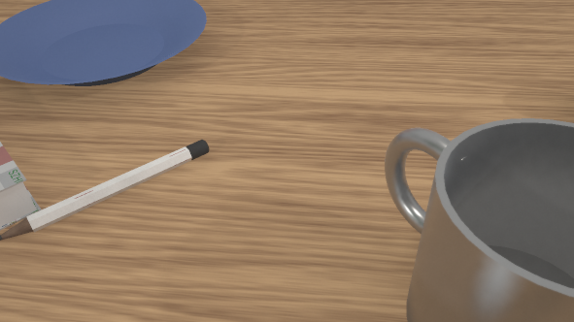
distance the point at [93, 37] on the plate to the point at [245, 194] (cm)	25.6
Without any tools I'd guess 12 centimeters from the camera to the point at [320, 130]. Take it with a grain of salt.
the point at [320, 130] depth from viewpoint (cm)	33.3
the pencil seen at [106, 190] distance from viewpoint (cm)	28.1
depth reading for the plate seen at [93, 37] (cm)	44.5
